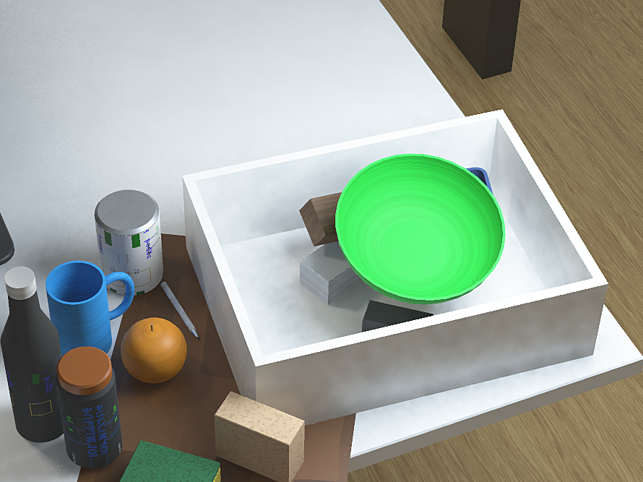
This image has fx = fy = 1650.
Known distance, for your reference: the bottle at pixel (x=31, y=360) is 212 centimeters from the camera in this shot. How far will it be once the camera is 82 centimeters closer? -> 130 centimeters
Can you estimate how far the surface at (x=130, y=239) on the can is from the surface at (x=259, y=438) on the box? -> 37 centimeters
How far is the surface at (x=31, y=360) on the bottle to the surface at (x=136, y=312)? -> 31 centimeters
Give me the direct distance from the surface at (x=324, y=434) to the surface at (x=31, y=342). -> 43 centimeters
